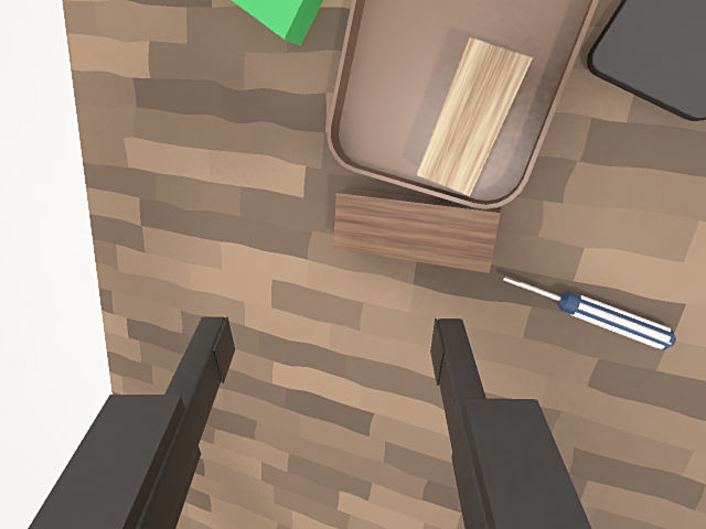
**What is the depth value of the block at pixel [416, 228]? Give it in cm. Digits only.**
26.4

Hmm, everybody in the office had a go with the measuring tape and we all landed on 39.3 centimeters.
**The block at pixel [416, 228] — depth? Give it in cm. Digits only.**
39.3

